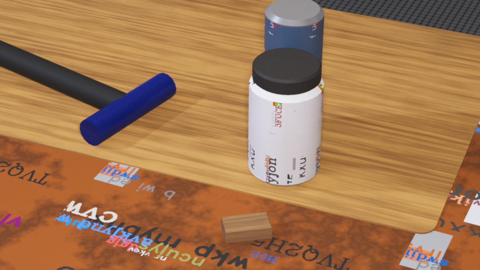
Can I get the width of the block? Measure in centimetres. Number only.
2.4
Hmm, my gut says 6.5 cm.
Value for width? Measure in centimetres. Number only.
2.4
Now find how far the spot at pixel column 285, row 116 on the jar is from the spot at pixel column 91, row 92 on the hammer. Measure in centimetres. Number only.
23.2
